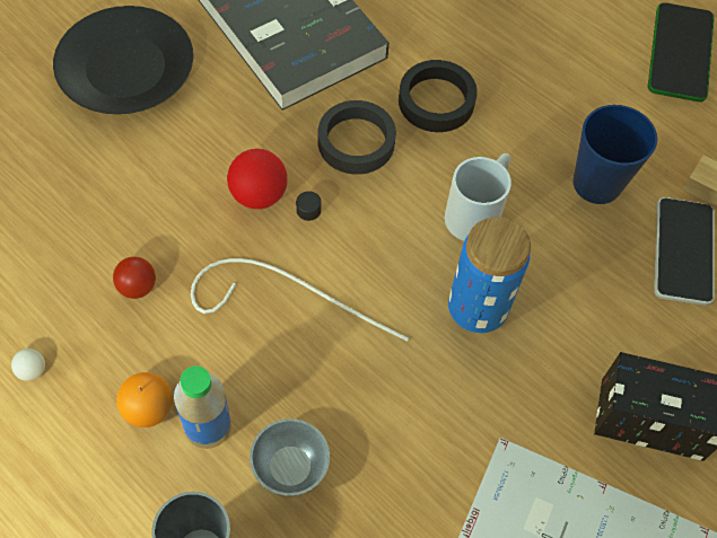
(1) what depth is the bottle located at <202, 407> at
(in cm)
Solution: 98.7 centimeters.
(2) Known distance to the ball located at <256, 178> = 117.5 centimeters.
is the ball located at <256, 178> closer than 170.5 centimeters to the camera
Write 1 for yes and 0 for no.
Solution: 1
